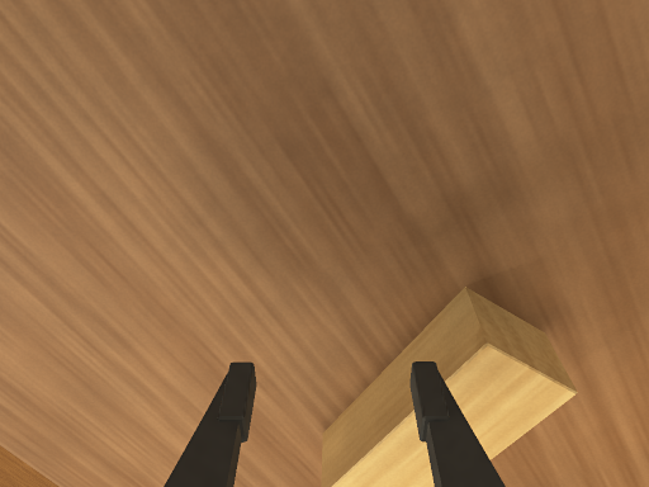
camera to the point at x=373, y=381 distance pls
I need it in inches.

Maybe 6.6 inches.

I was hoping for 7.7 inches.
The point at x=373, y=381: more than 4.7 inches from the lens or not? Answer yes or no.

Yes

